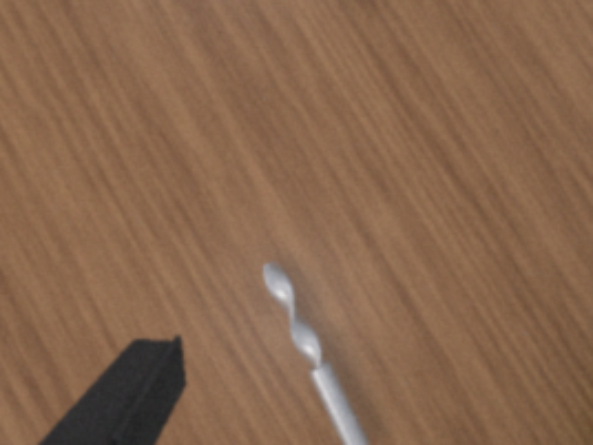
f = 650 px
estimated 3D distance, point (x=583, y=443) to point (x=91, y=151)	267 mm
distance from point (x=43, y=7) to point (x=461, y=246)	230 mm
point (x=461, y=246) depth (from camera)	311 mm
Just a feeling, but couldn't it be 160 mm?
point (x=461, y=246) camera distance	311 mm
